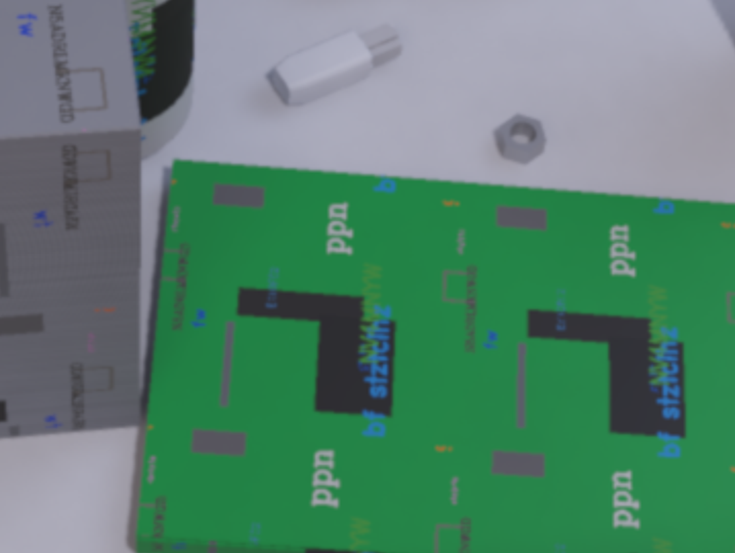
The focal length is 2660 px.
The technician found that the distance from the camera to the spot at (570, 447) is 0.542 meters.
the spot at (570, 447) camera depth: 0.542 meters.
